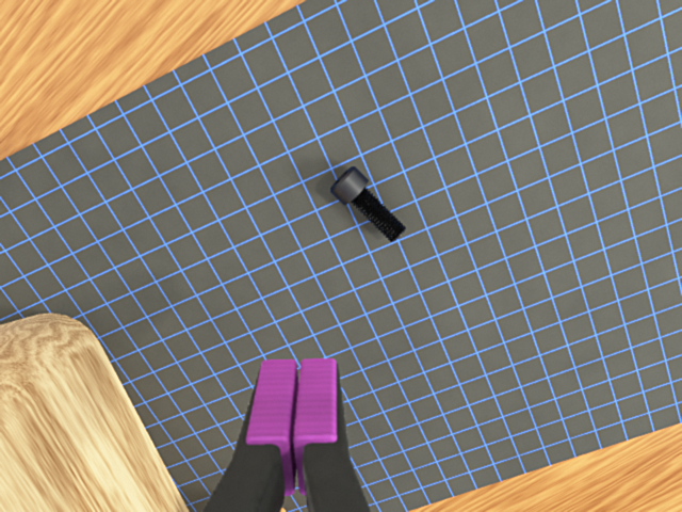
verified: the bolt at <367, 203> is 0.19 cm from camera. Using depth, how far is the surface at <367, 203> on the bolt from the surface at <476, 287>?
Roughly 0.072 m in a straight line.
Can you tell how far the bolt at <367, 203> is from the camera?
0.19 cm can't be right. It looks like about 0.19 m.
